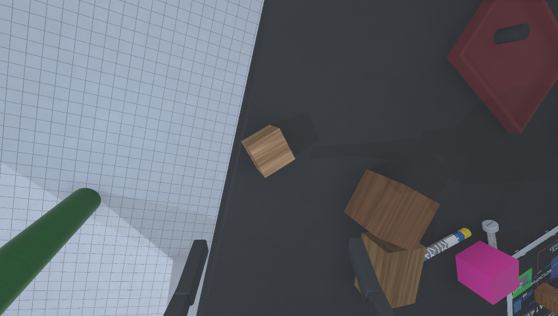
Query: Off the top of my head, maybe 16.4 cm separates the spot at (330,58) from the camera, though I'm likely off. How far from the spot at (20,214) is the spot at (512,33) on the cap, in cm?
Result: 124.1 cm.
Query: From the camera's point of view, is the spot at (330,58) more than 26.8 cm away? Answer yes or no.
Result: No.
